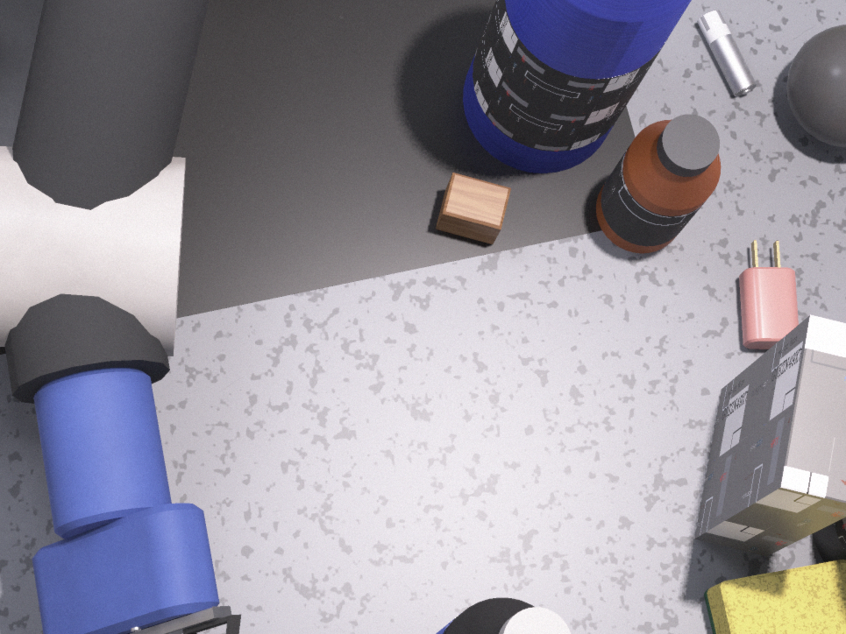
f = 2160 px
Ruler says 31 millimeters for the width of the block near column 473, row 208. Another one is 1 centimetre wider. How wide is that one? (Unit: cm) 4.1
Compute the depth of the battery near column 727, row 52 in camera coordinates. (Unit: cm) 111.4
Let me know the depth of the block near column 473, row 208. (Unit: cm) 106.2
